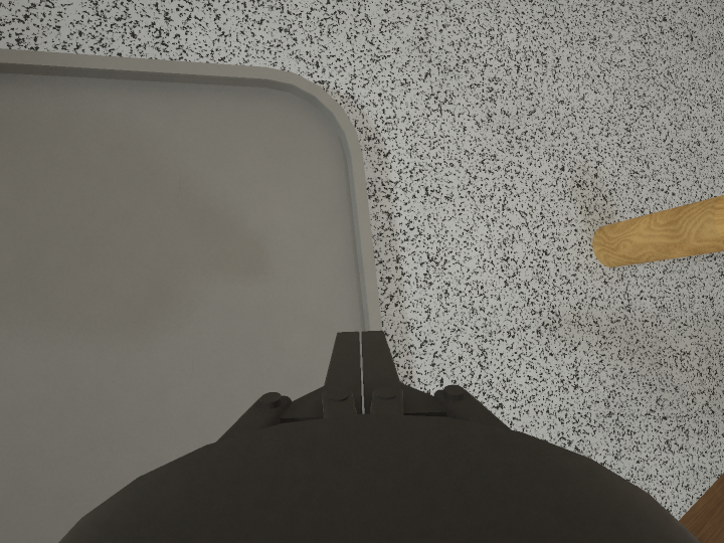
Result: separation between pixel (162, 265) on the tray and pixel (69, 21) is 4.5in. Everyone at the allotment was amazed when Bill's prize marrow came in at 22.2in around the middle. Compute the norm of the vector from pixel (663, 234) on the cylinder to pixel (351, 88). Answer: It comes to 7in.
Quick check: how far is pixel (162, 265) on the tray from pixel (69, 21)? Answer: 4.5in
